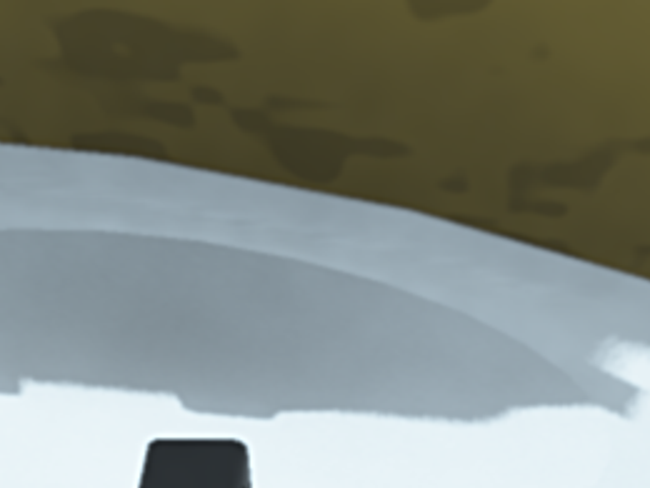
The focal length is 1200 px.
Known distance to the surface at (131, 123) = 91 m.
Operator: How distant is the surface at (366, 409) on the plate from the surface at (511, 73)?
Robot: 54 millimetres
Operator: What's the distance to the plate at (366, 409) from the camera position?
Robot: 125 millimetres
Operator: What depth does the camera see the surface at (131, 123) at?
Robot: It looks closer to 91 millimetres, so I'd double-check that 91 m.
